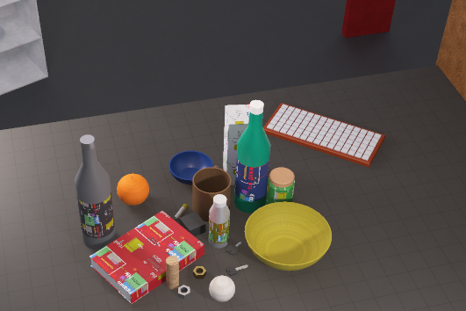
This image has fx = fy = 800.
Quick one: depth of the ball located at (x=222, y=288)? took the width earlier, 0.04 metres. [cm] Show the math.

Real size = 4.0 cm (your figure)
Endpoints: (213, 279), (231, 297)
Size in pixels = sqrt((231 - 213)^2 + (297 - 279)^2) = 25 px
Distance = focal length * real size / size in pixels = 800 * 4.0 / 25 = 128.0 cm
